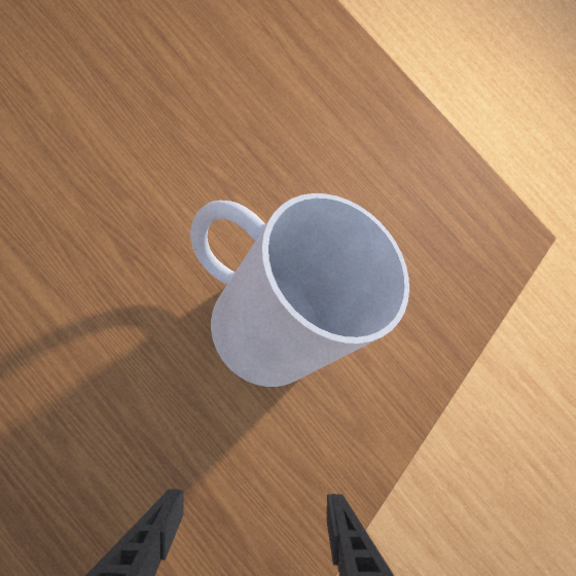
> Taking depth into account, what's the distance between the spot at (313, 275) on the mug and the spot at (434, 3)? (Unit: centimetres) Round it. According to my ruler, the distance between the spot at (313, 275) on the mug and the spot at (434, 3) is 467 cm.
467 cm.
